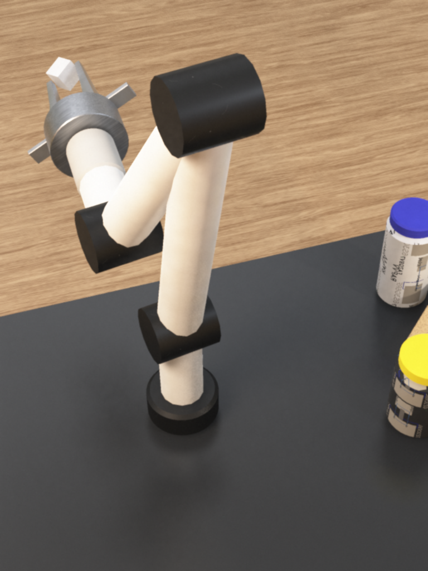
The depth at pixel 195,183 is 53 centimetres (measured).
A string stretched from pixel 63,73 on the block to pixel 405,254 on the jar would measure 30 centimetres.
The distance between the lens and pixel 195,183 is 53 centimetres.
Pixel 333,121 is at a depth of 185 centimetres.
